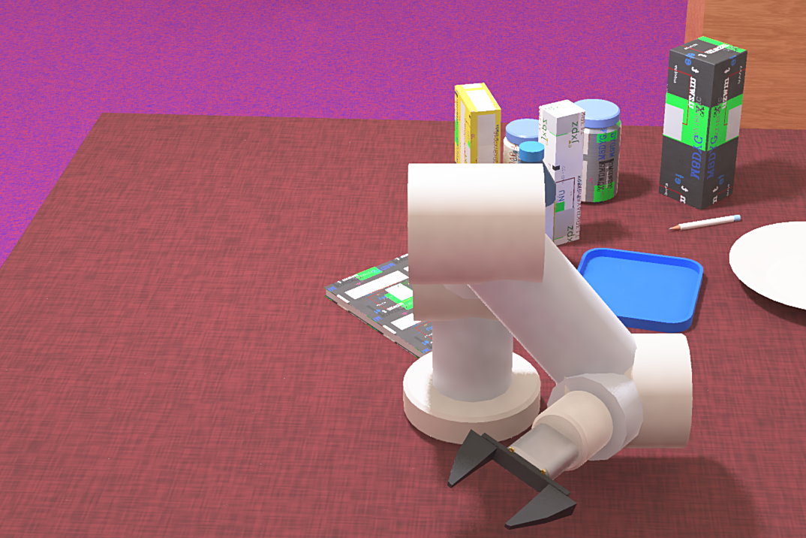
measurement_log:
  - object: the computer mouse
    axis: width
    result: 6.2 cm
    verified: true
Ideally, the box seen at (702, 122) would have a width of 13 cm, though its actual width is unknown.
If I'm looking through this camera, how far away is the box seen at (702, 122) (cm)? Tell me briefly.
About 189 centimeters.
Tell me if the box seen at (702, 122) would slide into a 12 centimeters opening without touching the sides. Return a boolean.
true
